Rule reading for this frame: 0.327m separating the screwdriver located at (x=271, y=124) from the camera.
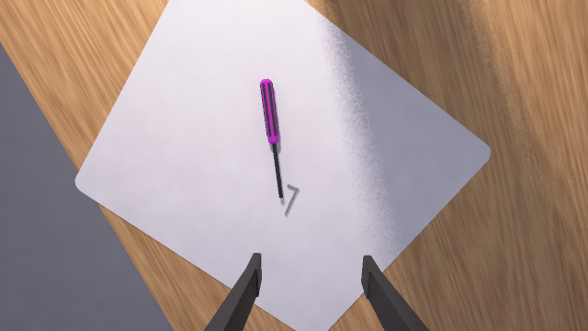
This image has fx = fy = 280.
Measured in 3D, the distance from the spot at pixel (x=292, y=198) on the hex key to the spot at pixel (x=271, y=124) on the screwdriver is 0.099m.
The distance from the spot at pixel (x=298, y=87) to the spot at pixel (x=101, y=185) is 0.295m.
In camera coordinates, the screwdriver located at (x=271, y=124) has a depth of 0.327m.
